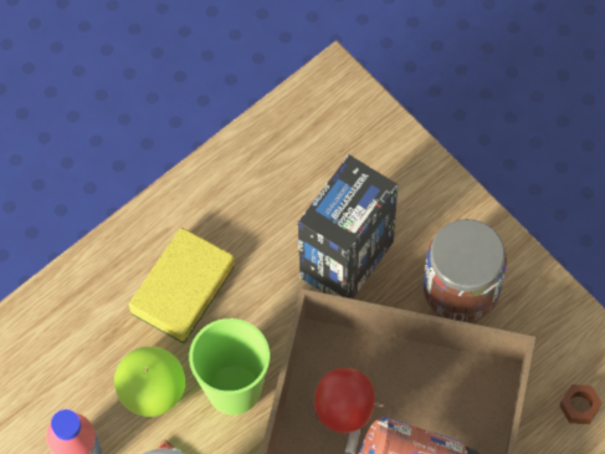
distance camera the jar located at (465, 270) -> 2.02 m
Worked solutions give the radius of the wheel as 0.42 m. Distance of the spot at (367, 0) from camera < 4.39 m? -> Yes
